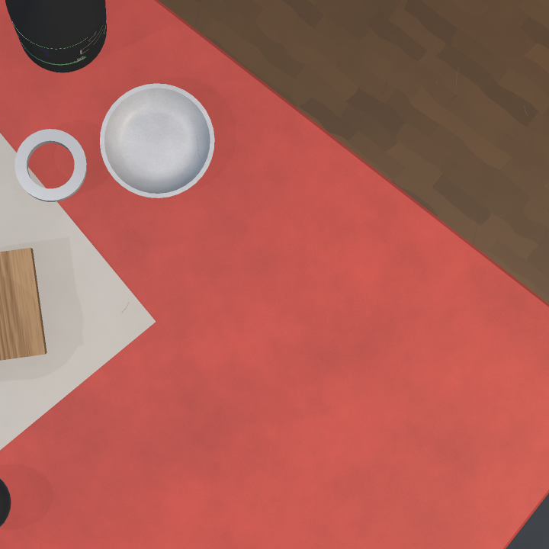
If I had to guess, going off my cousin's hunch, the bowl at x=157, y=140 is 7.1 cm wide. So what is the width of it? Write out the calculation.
Depth ~ 116.9 cm
Edge pixels: (100, 140), (213, 140)
Apparent size = 213 - 100 = 113 px
Focal length ~ 1740 px
Actual size = depth * apparent size / focal length = 116.9 * 113 / 1740 = 7.6 cm
